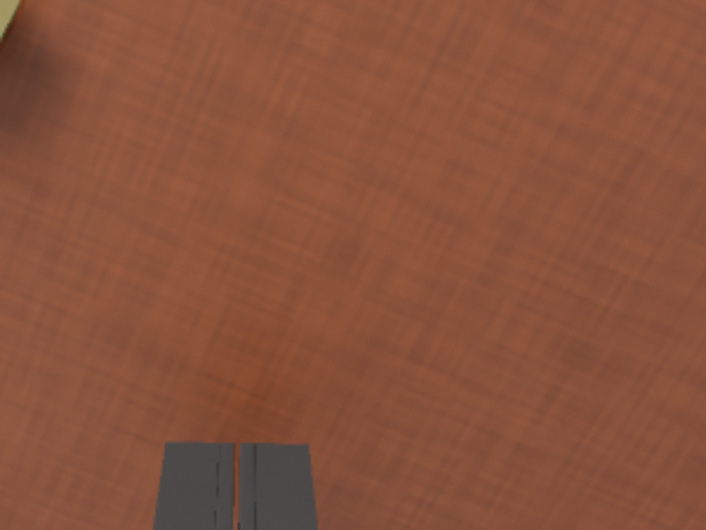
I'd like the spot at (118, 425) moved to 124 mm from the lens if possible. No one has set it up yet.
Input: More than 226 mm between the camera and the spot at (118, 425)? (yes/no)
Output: No.
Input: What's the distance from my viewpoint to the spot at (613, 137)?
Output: 152 mm.
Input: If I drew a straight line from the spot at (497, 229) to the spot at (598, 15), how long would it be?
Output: 34 mm.
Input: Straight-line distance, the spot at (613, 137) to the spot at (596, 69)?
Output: 10 mm.
